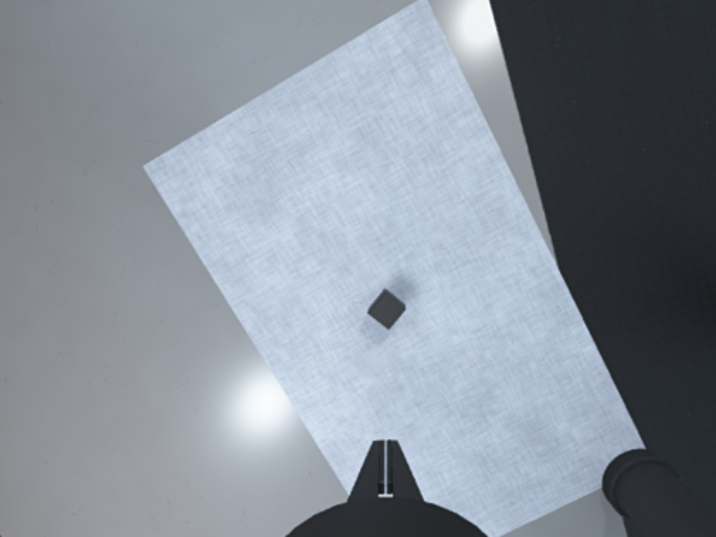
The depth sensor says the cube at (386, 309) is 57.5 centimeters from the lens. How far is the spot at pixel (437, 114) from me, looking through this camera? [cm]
57.9

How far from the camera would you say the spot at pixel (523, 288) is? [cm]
59.5

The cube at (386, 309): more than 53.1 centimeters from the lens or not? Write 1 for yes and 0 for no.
1

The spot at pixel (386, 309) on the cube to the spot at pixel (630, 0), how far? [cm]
166.7

